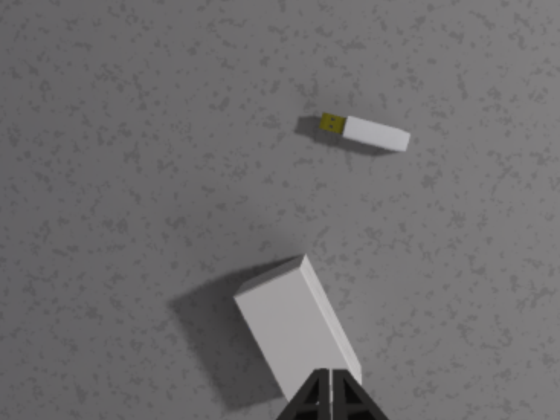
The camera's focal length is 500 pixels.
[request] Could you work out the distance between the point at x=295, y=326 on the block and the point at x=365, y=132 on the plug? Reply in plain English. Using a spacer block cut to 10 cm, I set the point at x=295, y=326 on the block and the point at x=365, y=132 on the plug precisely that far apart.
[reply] Straight line: 10 cm.
